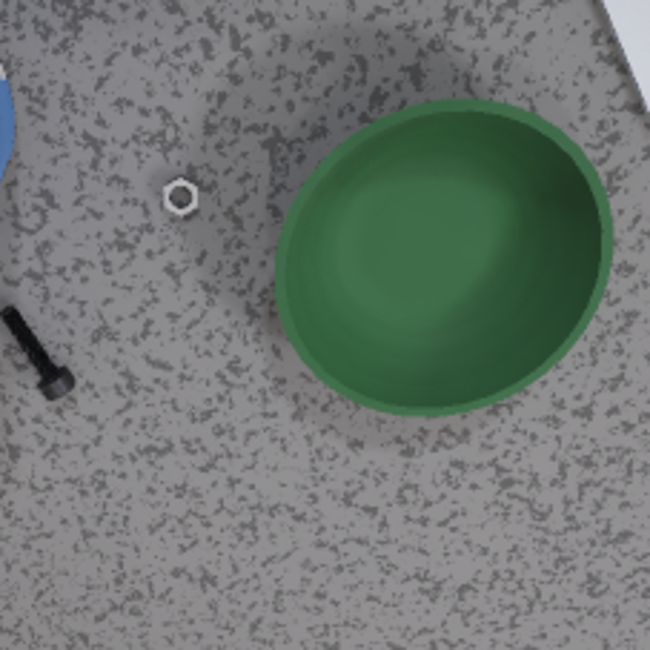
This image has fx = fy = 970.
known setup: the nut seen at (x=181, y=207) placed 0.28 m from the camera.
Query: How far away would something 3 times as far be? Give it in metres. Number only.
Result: 0.84
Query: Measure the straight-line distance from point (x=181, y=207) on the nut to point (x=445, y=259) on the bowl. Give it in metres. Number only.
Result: 0.078
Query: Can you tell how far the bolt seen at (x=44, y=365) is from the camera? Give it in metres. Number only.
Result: 0.291
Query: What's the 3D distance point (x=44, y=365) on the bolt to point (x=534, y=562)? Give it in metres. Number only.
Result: 0.183
